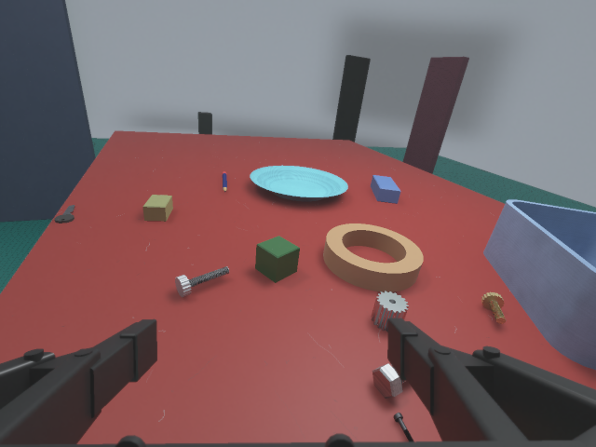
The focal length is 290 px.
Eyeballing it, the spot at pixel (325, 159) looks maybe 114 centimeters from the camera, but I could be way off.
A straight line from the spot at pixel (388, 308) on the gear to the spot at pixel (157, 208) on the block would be 31 centimeters long.
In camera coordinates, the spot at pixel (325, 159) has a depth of 82 centimeters.
